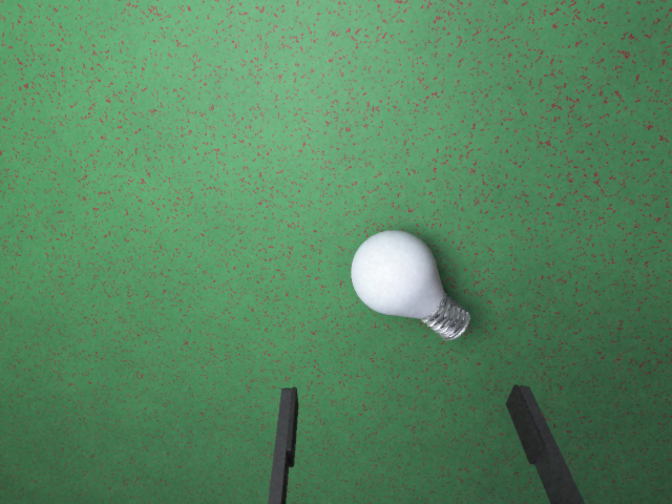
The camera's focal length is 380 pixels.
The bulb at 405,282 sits 22.4 centimeters from the camera.
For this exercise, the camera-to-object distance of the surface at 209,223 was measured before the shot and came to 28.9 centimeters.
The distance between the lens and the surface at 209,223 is 28.9 centimeters.
